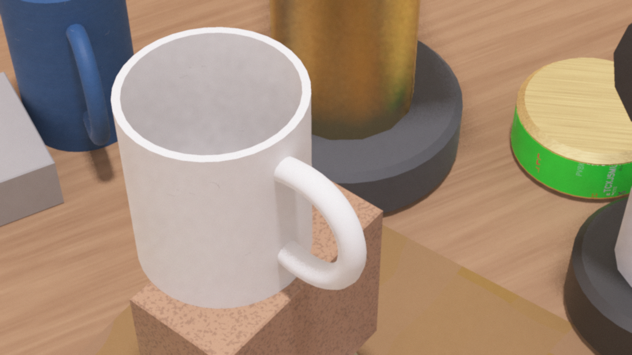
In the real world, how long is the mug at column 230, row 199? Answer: 10.4 centimeters
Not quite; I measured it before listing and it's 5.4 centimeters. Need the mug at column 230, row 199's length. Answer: 5.4 centimeters
